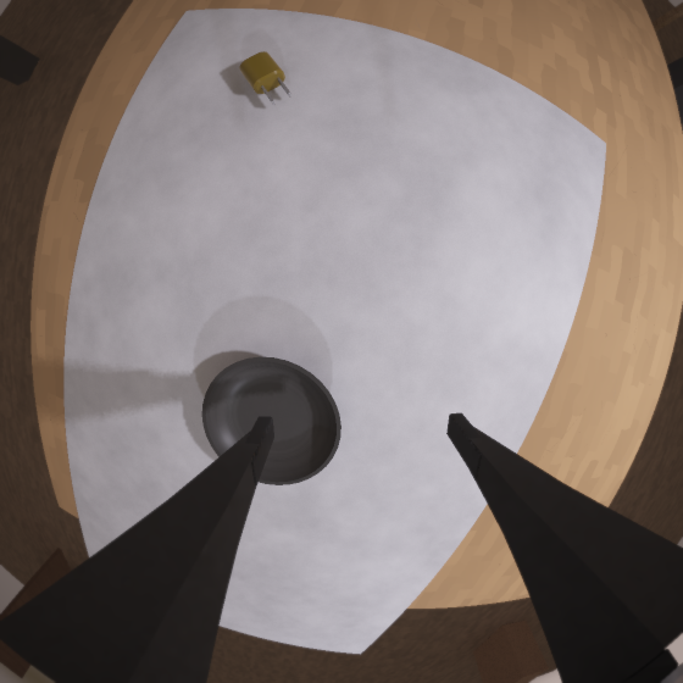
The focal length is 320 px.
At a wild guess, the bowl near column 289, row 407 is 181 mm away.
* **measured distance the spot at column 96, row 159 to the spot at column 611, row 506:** 2610 mm
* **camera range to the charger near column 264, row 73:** 156 mm
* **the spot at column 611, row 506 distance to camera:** 1330 mm
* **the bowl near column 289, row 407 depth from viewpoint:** 216 mm
